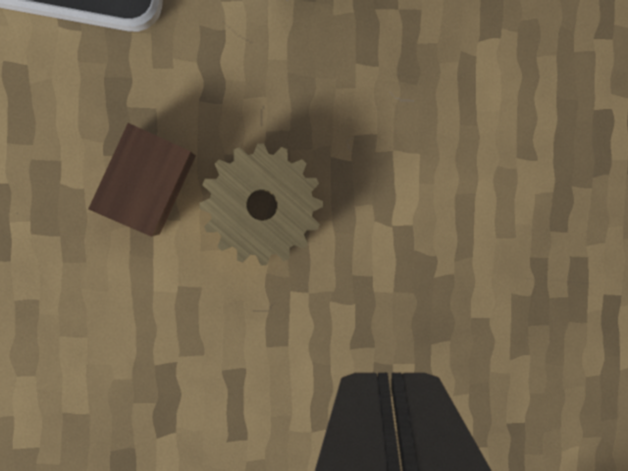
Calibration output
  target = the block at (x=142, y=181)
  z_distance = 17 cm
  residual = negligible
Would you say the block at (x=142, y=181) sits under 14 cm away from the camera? no
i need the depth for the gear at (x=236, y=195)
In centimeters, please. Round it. 17 cm.
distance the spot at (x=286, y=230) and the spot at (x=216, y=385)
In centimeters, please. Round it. I get 7 cm.
